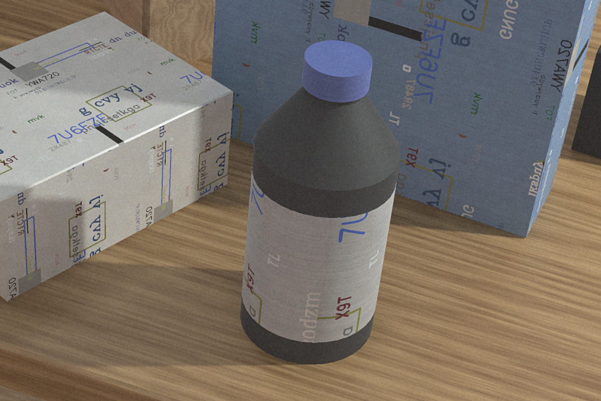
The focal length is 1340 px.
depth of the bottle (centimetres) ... 59.6
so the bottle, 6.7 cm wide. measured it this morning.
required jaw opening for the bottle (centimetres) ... 6.7
